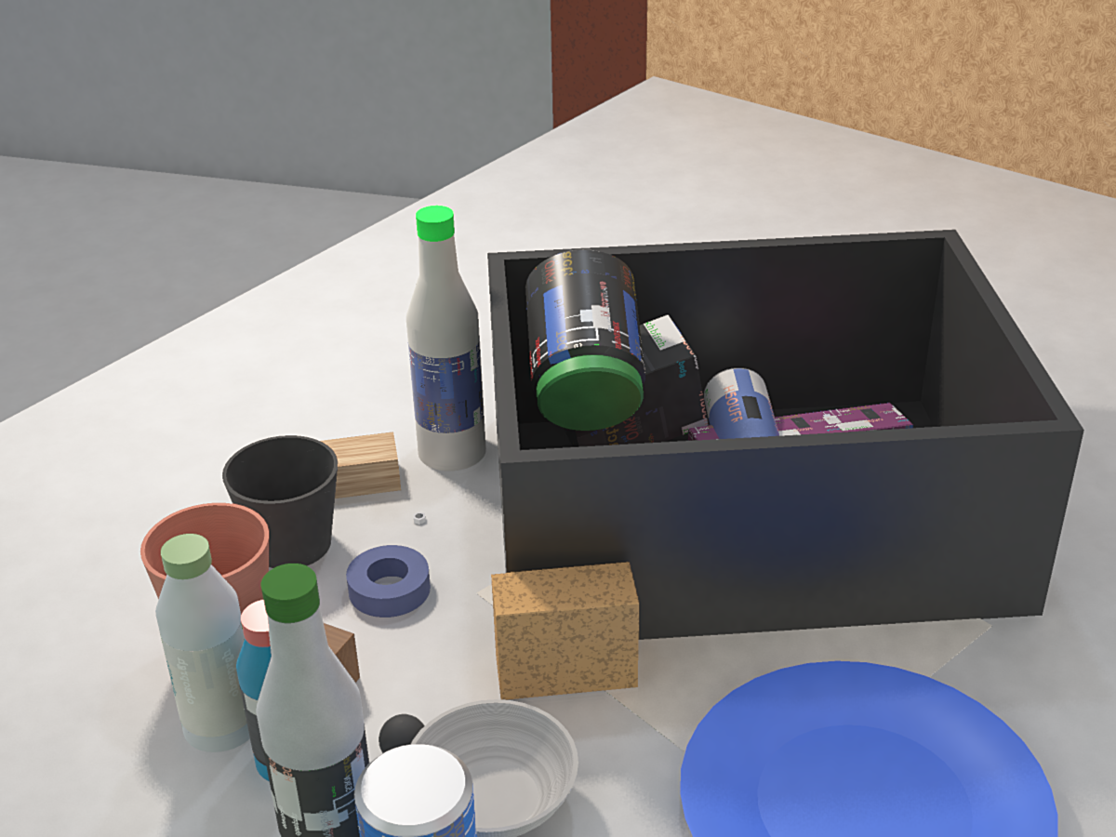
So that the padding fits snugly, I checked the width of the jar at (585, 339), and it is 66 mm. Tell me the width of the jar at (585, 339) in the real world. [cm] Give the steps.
Physical size ≈ 6.6 cm (your figure)
No estimate is needed, so the answer is 6.6 cm.
